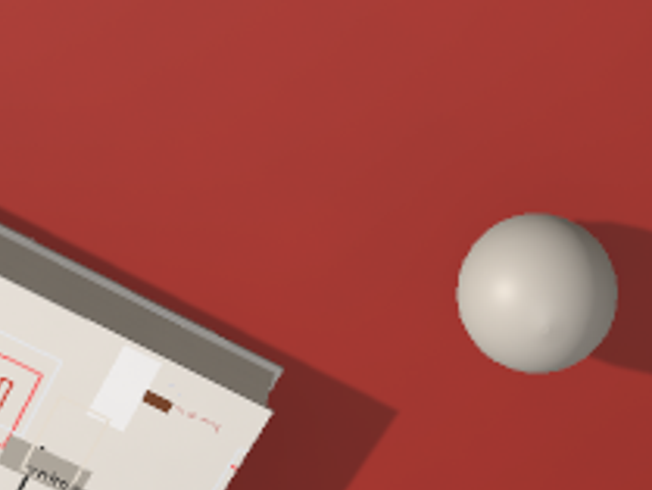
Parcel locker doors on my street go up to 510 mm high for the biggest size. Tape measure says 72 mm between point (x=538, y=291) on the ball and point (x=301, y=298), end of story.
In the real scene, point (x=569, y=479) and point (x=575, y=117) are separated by 107 mm, point to point.
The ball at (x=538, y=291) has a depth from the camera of 242 mm.
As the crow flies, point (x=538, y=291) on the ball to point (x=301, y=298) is 72 mm.
